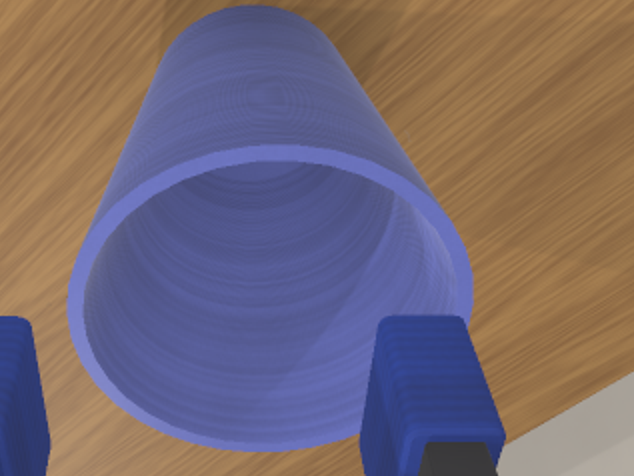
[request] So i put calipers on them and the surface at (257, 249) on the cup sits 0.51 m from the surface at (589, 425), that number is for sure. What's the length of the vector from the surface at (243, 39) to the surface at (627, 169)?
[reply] approx. 0.12 m
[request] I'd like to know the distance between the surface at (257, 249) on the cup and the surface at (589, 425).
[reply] 0.51 m
